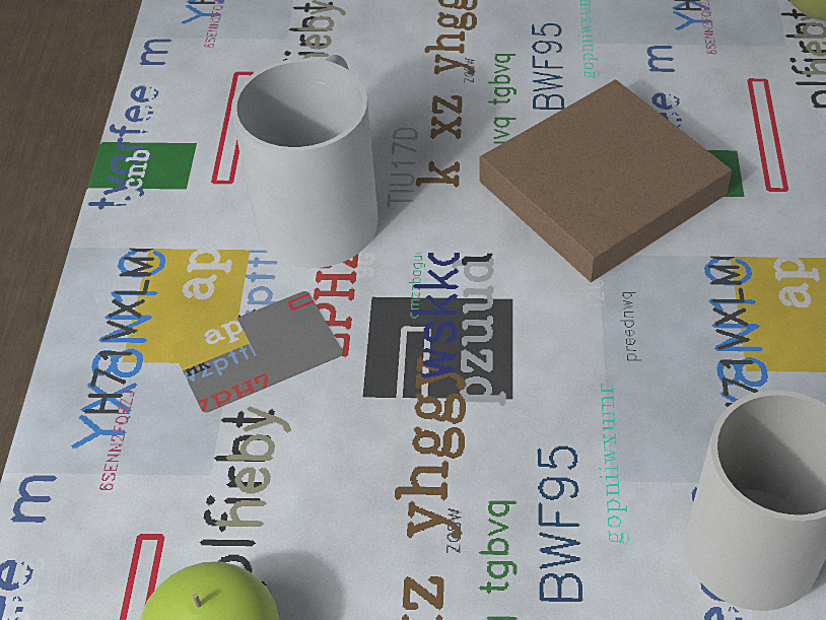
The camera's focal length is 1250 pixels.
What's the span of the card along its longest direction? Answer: About 8.6 centimeters
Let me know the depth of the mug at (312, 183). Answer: About 70.7 centimeters
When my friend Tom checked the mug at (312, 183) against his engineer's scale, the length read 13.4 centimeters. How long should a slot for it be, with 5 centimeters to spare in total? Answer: 18.4 centimeters
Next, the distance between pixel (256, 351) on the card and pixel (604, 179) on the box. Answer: About 25.6 centimeters
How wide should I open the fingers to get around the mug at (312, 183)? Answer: About 8 centimeters
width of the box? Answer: About 12.9 centimeters
